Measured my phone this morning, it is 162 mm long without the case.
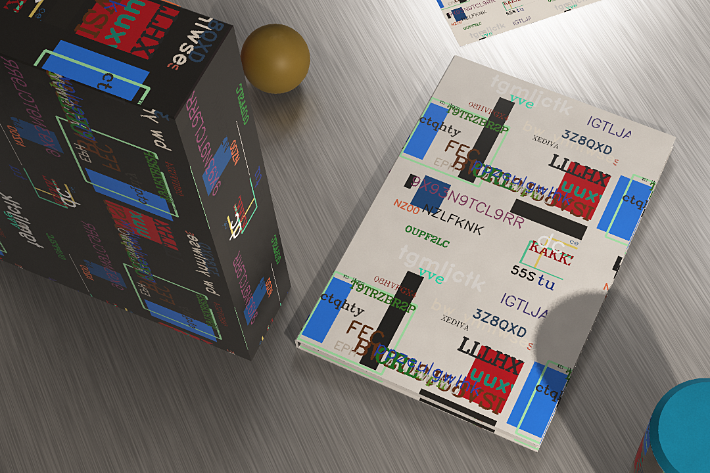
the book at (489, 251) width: 167 mm
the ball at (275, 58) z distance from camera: 903 mm
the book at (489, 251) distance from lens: 866 mm
